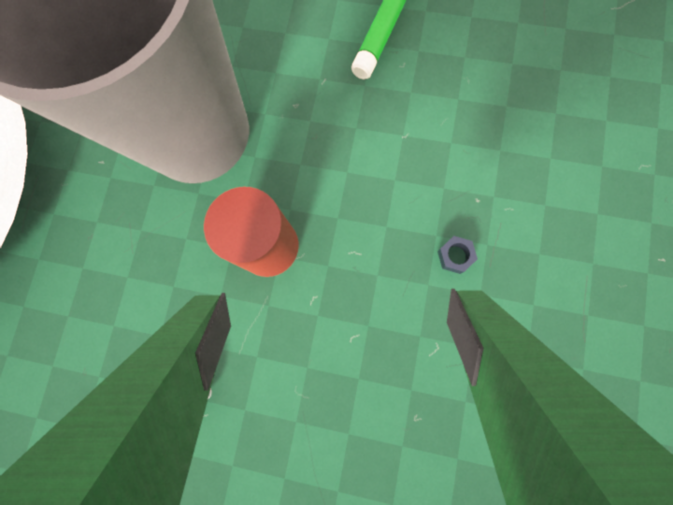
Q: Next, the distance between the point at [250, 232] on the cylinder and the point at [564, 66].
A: Roughly 15 centimetres
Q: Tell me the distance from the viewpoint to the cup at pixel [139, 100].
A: Roughly 10 centimetres
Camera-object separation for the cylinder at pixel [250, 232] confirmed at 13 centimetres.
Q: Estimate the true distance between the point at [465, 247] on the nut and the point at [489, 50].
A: Roughly 9 centimetres
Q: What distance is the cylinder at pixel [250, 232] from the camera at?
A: 13 centimetres
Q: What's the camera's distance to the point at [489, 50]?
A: Roughly 18 centimetres
